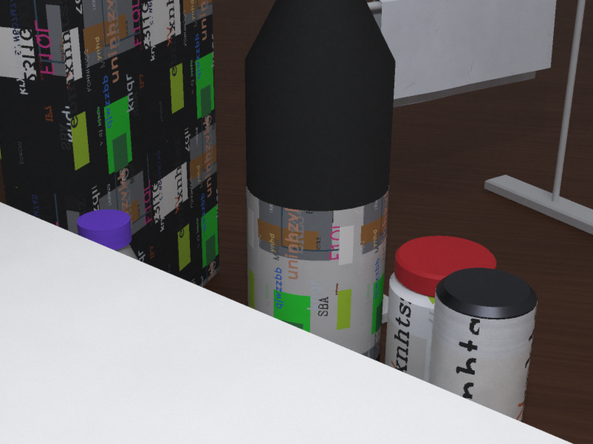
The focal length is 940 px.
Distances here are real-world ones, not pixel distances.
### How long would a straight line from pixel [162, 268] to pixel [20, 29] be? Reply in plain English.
About 23 cm apart.

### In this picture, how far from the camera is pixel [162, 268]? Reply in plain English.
It's about 71 cm away.

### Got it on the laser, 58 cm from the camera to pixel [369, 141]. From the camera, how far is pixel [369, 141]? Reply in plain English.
The camera is 58 cm from pixel [369, 141].

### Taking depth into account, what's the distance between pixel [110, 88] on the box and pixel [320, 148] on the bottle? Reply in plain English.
It comes to 17 cm.

